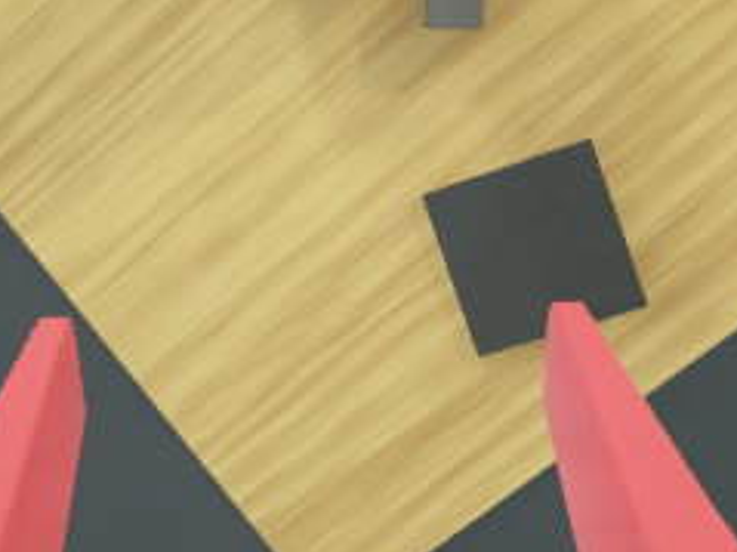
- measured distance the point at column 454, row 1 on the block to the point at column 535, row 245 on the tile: 87 millimeters
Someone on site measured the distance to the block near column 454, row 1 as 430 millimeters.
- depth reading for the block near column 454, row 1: 430 millimeters
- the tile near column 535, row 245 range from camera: 453 millimeters
